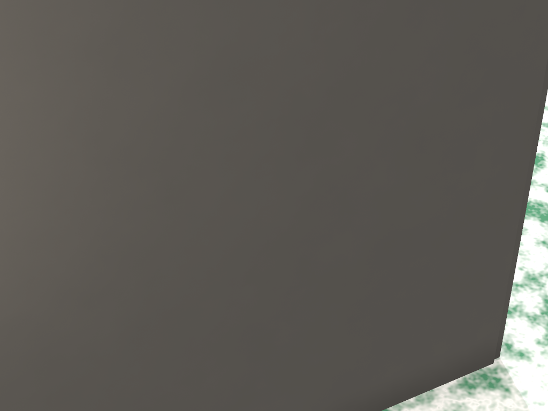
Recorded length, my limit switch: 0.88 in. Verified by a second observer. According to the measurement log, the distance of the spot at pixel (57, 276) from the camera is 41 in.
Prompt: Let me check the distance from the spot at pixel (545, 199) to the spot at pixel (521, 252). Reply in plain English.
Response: Taking depth into account, the spot at pixel (545, 199) and the spot at pixel (521, 252) are 3.9 in apart.

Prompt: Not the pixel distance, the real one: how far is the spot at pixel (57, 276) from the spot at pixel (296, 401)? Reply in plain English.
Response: The Euclidean distance from the spot at pixel (57, 276) to the spot at pixel (296, 401) measures 12.6 in.

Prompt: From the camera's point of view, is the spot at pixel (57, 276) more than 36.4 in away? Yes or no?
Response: Yes

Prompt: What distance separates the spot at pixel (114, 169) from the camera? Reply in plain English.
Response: Seen from the camera, the spot at pixel (114, 169) lies at a depth of 39.8 in.

